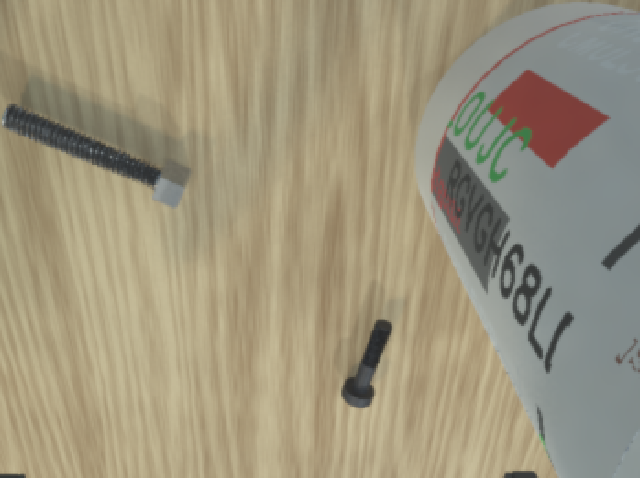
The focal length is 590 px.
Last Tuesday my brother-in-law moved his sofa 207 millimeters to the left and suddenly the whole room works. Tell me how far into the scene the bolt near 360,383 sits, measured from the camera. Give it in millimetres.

134

